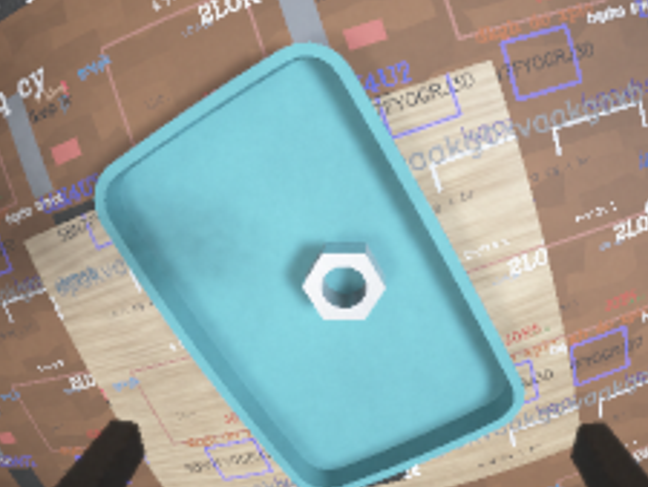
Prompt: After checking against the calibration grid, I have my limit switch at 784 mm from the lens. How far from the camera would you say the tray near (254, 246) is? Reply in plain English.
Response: The tray near (254, 246) sits about 293 mm away.

